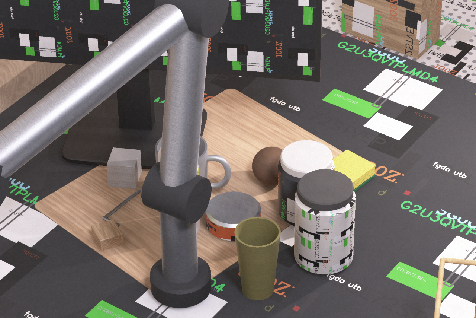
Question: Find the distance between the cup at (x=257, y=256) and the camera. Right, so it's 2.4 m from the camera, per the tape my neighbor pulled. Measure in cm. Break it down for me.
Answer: Depth ≈ 240.0 cm (given)
Answer: 240.0 cm
